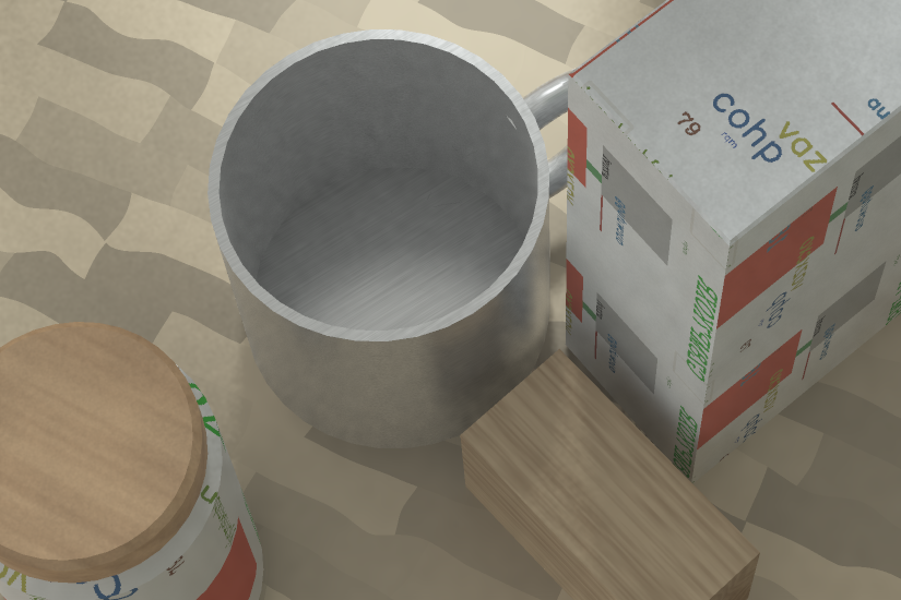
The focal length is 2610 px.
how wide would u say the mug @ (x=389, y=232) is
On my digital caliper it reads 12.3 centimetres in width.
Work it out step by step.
True size ≈ 12.3 cm (given)
There's nothing to calculate: the width is 12.3 cm.
